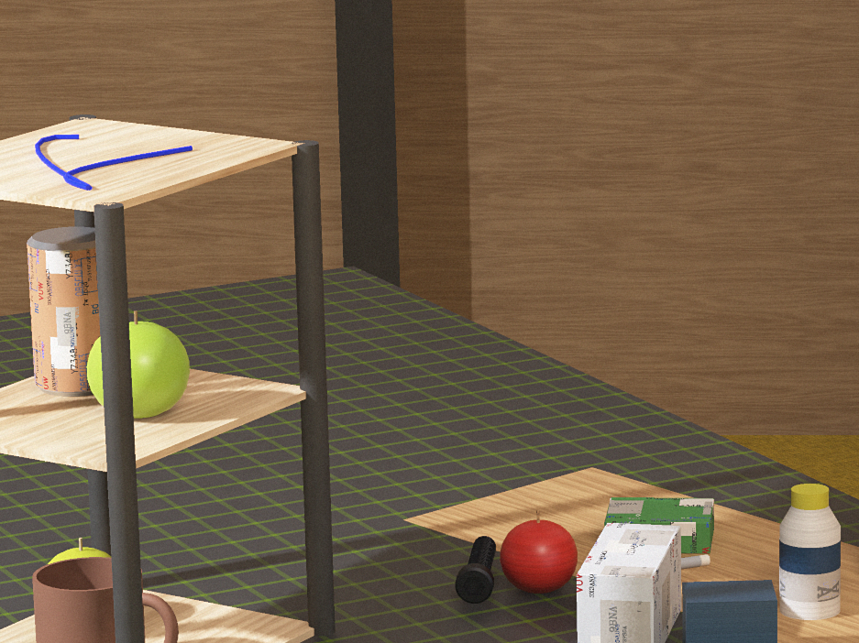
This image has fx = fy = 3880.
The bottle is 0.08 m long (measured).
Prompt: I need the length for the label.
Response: 0.08 m.

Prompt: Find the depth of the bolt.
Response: 2.31 m.

